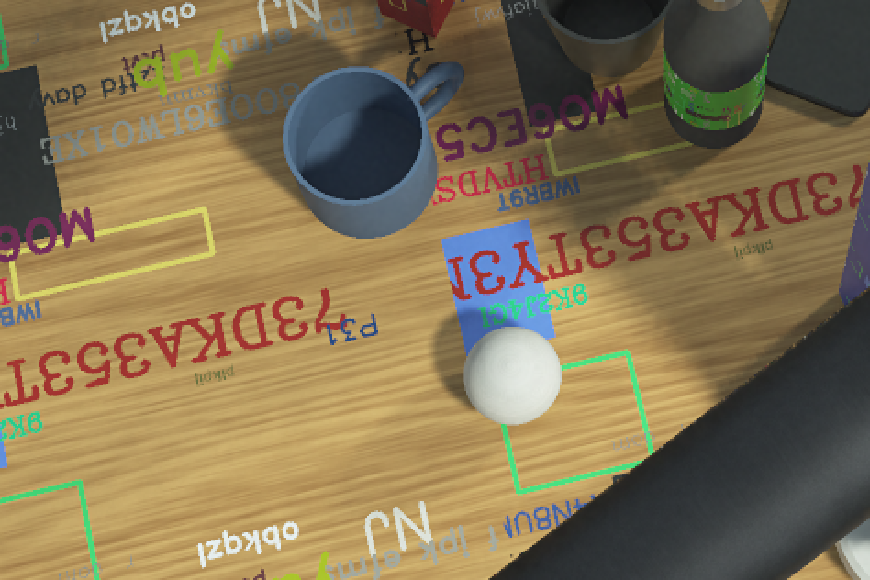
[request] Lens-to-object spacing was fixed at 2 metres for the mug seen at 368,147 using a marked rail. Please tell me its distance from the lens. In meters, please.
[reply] 2
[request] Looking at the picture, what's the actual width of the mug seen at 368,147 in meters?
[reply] 0.1
